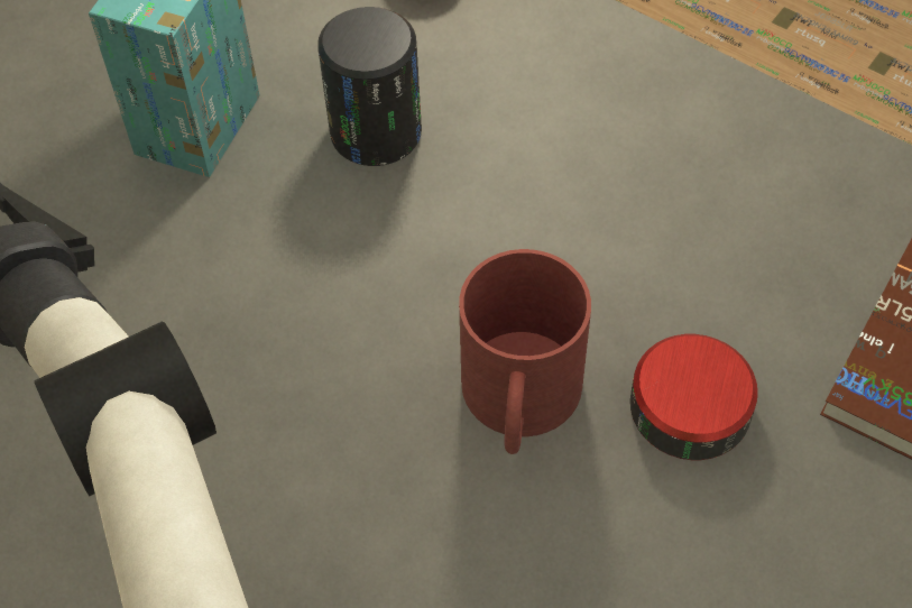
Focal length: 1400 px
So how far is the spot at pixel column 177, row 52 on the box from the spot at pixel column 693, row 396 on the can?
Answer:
43.4 cm
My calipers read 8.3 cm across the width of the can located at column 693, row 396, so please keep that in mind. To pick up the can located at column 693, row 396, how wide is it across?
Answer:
8.3 cm
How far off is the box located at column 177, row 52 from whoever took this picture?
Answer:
99.2 cm
